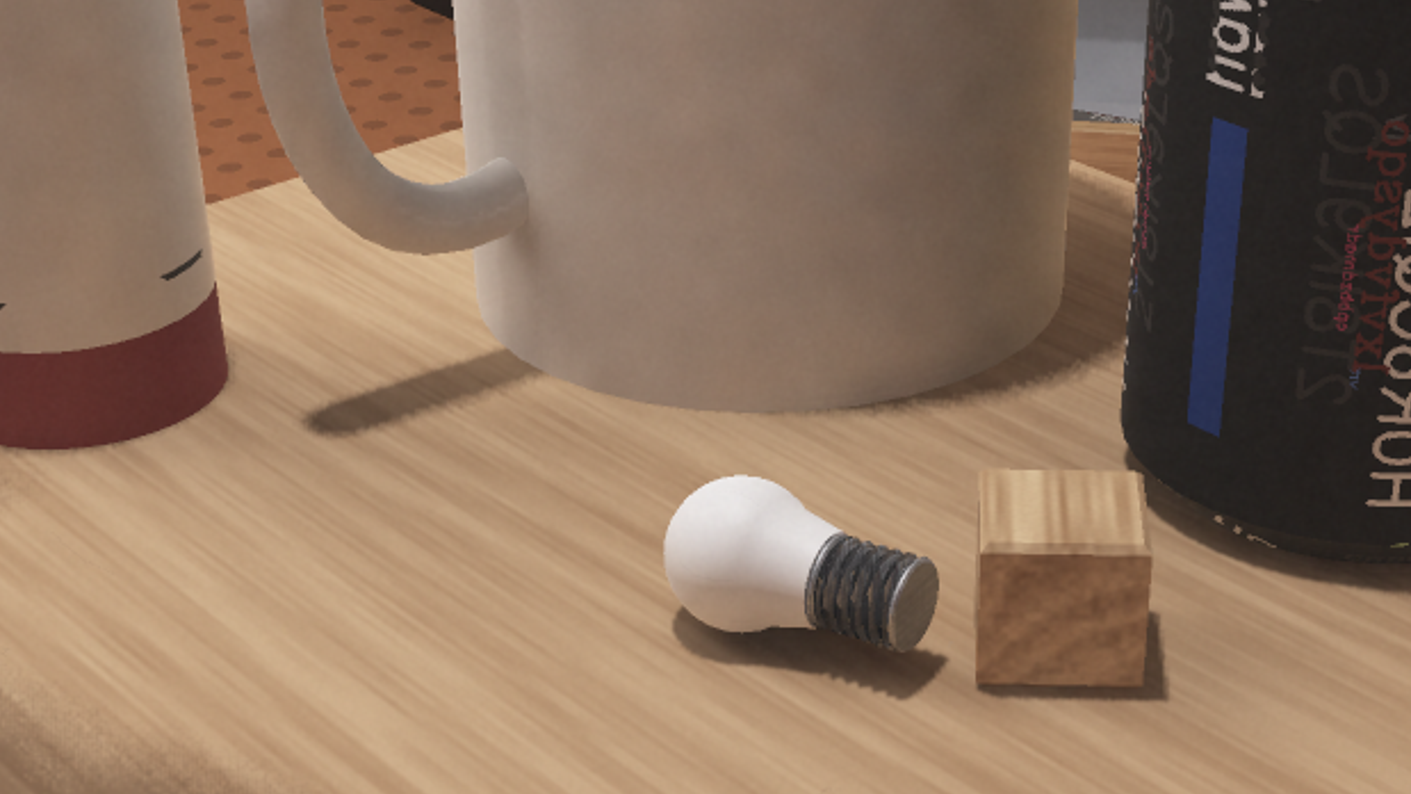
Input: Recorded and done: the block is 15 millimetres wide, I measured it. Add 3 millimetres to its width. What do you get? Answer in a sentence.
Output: It works out to 18 millimetres.
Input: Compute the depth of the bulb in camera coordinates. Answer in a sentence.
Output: The distance between the lens and the bulb is 235 millimetres.
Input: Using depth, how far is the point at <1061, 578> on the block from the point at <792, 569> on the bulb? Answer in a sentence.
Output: The Euclidean distance from the point at <1061, 578> on the block to the point at <792, 569> on the bulb measures 24 millimetres.
